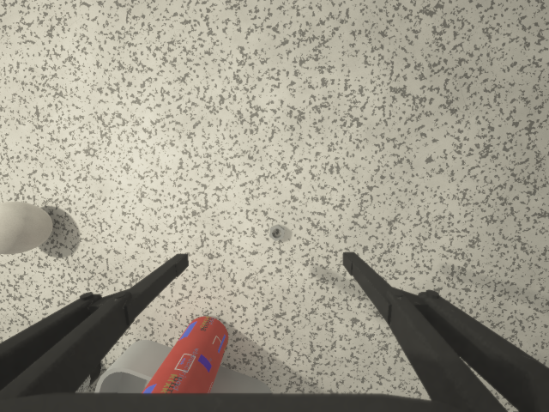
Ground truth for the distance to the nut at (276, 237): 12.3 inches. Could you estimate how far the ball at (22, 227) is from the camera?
11 inches.
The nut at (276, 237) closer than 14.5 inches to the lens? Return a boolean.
true
